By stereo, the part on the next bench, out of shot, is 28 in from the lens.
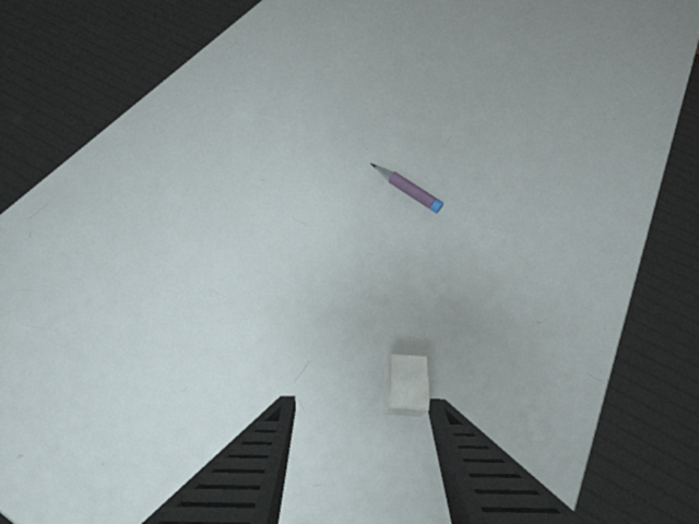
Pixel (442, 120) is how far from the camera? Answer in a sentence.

It's 19.1 in away.

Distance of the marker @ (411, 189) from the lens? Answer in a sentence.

Its depth is about 16.6 in.

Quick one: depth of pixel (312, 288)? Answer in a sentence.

The depth is 14.8 in.

